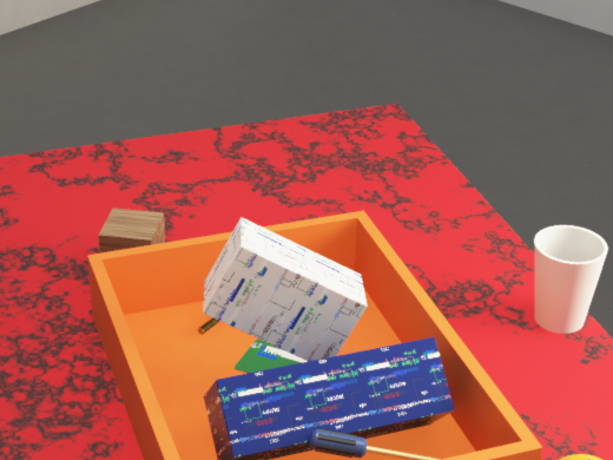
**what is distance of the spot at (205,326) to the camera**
128.9 cm

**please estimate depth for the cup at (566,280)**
127.2 cm

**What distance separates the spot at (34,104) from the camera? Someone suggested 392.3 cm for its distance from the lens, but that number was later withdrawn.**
373.9 cm

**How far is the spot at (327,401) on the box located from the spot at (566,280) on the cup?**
31.5 cm

